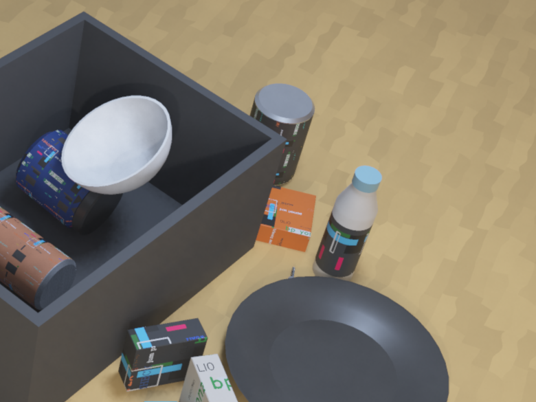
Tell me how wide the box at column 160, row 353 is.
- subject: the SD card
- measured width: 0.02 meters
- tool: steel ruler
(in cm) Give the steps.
Distance from the camera ≈ 134.8 cm
Endpoints: (120, 361), (205, 346)
Span in pixels = √((205 - 120)² + (361 - 346)²) = 86 px
Focal length ≈ 1290 px
Real span = distance from the camera × span in pixels / focal length = 134.8 × 86 / 1290 = 9.0 cm
